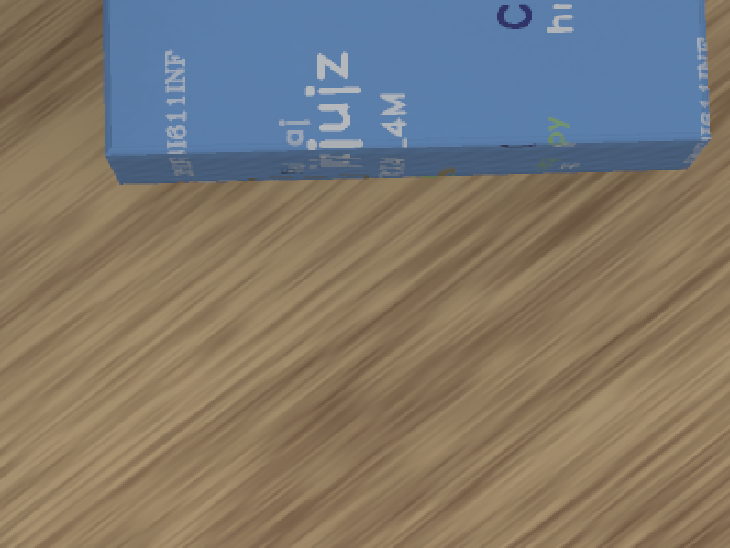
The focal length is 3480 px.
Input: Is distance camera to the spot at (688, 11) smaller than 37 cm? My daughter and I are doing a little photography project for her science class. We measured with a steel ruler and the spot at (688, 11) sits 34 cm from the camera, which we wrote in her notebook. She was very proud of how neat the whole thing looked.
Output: yep
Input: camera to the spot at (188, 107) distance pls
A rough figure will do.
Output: The depth is 34 cm.
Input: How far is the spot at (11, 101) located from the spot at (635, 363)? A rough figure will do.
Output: It comes to 7 cm.
